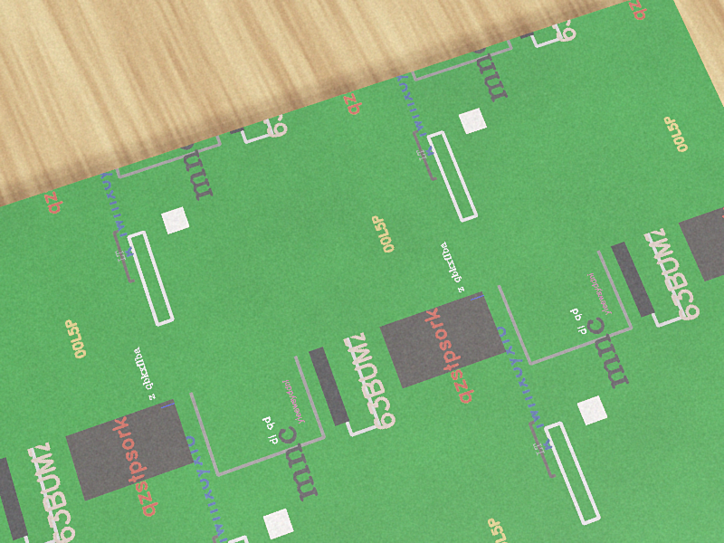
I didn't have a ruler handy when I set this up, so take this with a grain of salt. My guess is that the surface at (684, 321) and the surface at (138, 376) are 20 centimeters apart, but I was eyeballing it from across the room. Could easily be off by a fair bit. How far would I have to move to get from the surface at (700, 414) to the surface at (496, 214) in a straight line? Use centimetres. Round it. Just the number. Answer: 8
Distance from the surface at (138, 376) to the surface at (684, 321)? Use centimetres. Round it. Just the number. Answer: 15
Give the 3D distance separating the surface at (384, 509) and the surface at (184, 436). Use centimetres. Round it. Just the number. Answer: 6
